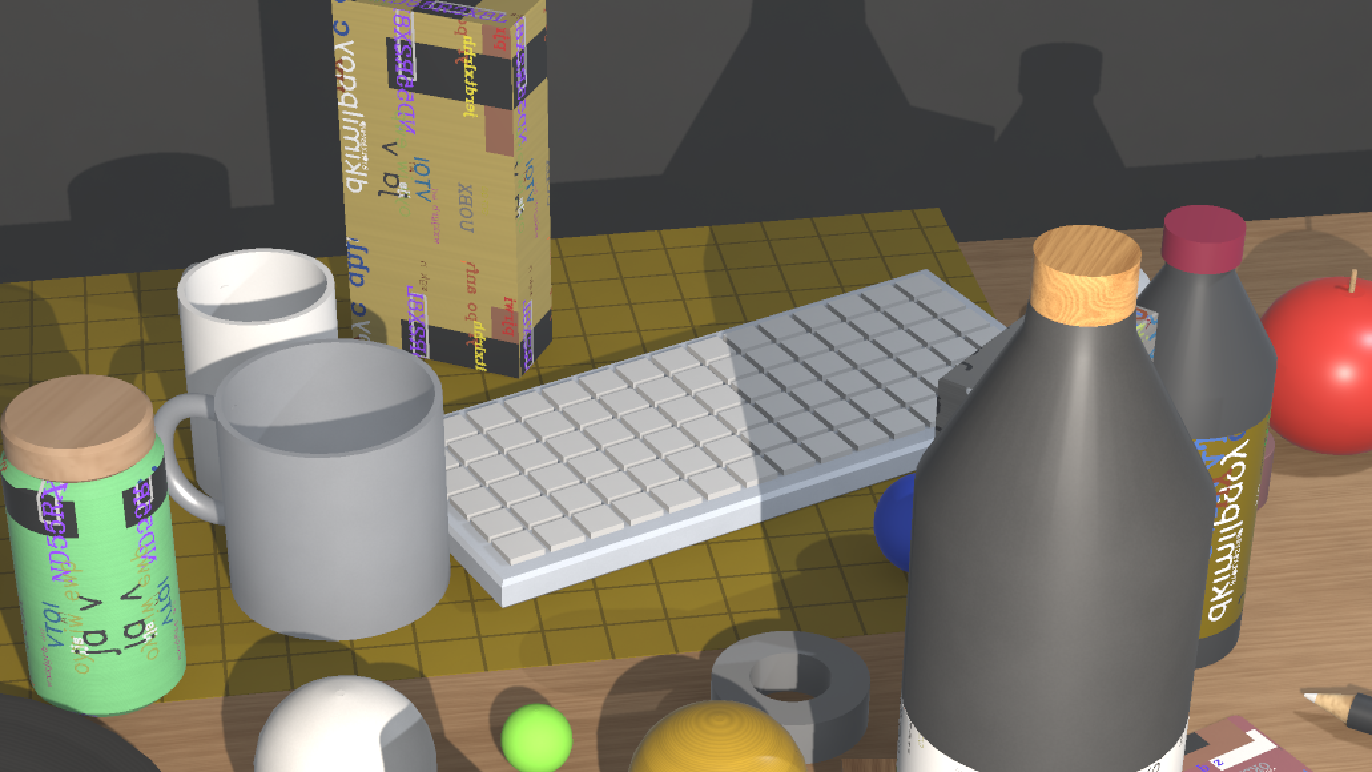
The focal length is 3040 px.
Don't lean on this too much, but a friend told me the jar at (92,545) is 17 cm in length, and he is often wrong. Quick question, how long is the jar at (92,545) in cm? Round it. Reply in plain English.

It measures roughly 13 cm.

